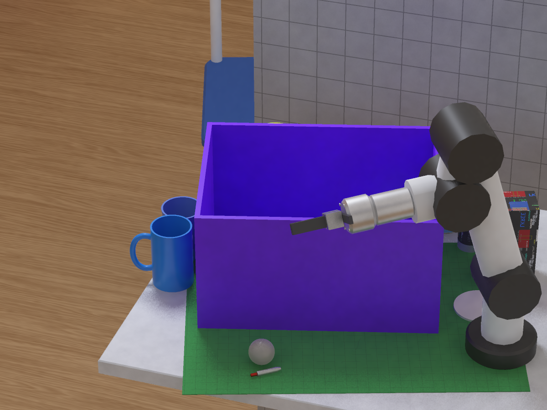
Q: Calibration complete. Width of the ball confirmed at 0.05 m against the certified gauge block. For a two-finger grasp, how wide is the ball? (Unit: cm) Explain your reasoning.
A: Real span = 5.0 cm (from the question)
Answer: 5.0 cm
